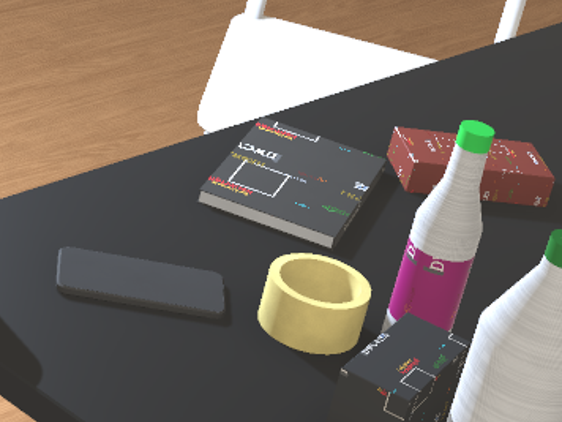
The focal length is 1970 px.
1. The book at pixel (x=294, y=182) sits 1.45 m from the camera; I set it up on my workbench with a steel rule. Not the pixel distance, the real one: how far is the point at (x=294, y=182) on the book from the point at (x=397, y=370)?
about 0.31 m
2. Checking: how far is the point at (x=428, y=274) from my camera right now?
about 1.24 m
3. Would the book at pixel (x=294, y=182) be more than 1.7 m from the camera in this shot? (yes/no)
no
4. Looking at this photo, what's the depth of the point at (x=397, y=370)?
about 1.17 m
